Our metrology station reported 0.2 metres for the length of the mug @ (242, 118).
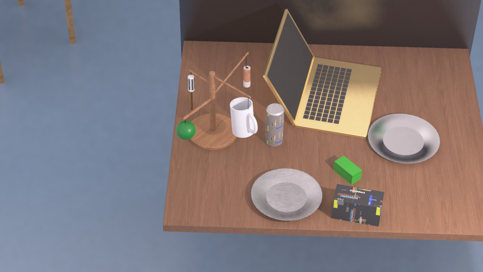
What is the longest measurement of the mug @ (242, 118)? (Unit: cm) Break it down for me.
Physical size ≈ 20.0 cm (from the question)
So the length is 20.0 cm.
